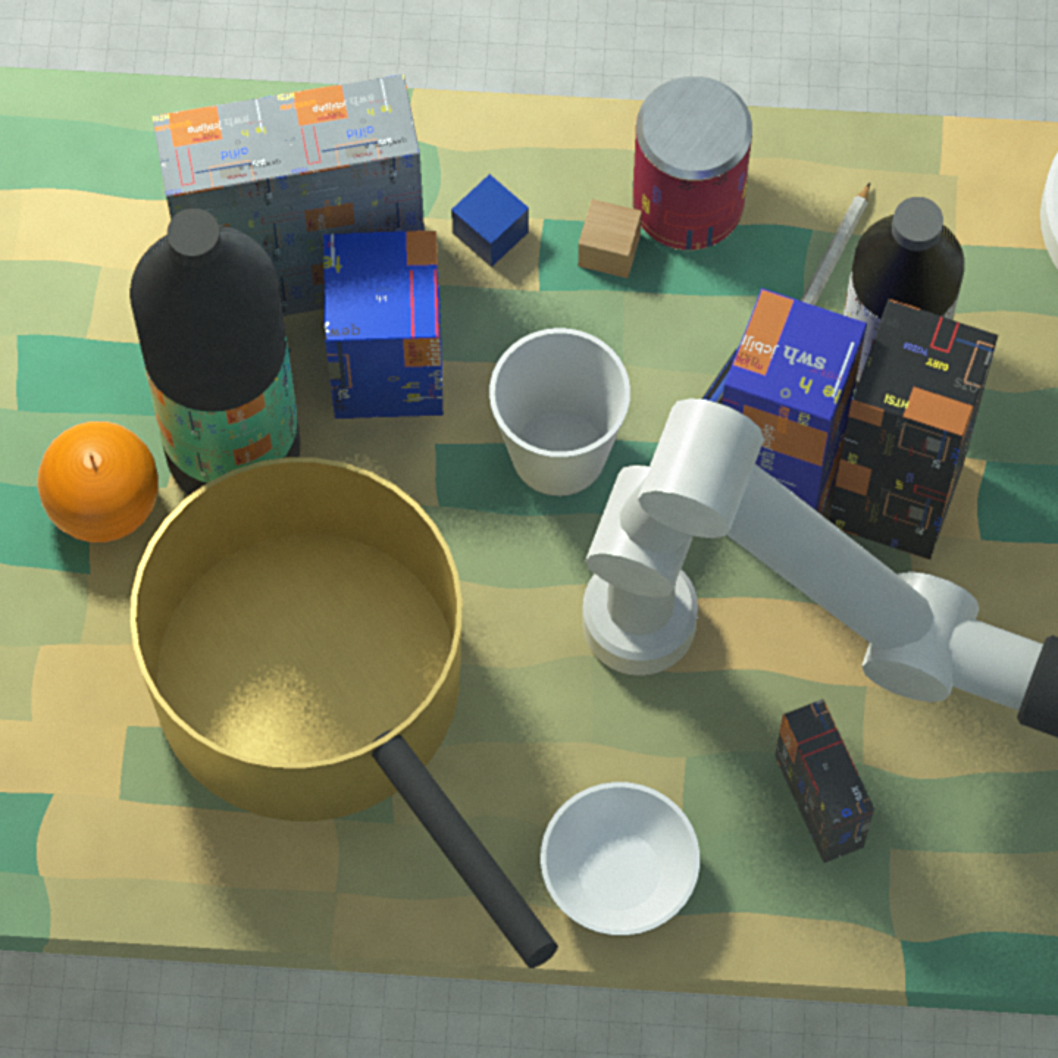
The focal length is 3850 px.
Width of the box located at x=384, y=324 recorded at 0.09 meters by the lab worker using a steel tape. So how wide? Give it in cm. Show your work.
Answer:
True size ≈ 9.0 cm, as given
No estimate is needed, so the answer is 9.0 cm.
